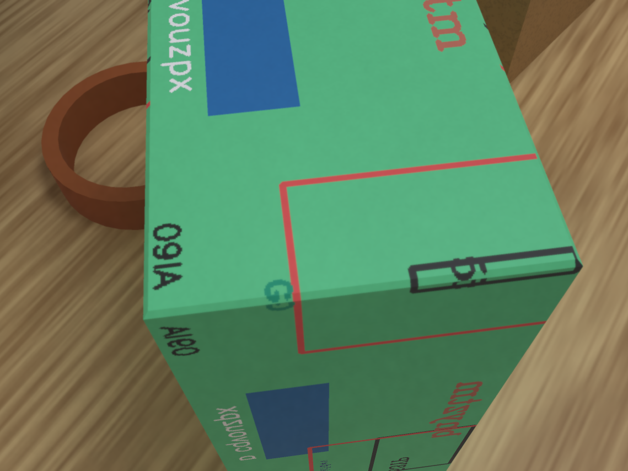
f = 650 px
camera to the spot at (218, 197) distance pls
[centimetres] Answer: Approx. 9.6 cm.
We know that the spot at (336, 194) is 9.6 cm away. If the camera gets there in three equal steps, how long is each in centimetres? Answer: 3.2 cm.
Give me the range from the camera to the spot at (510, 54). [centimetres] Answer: Approx. 34.5 cm.
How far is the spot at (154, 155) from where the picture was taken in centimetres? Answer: Approx. 10.1 cm.
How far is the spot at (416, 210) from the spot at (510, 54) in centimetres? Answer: Approx. 28.2 cm.
